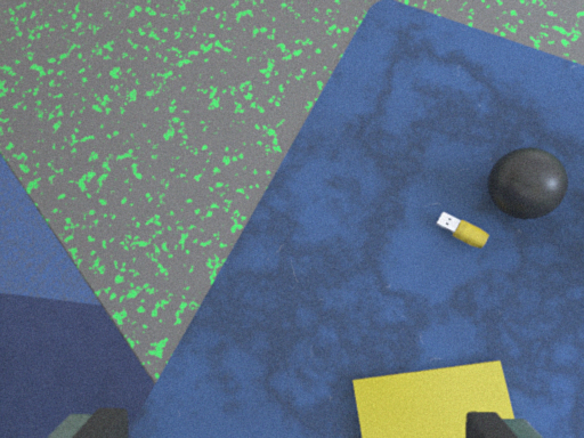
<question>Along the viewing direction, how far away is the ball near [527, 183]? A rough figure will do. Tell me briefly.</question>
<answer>Around 26 cm.</answer>
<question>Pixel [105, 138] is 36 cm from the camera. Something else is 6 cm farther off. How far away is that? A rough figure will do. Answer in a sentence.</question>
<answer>That comes to 42 cm.</answer>
